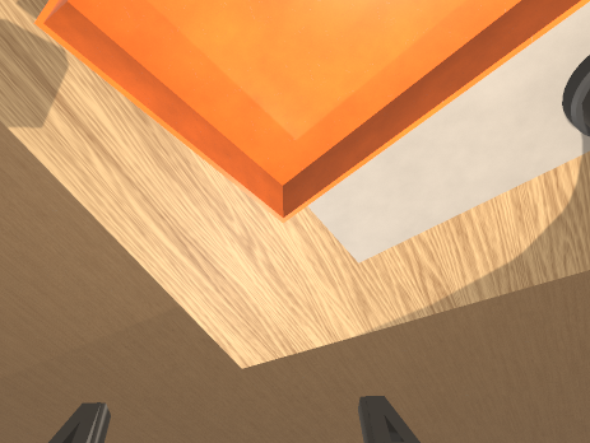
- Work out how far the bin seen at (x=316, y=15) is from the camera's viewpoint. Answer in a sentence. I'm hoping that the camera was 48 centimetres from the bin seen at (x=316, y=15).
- The depth of the bin seen at (x=316, y=15) is 39.7 centimetres.
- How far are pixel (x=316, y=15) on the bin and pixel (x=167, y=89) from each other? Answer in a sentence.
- From pixel (x=316, y=15) on the bin to pixel (x=167, y=89) it is 14.4 centimetres.
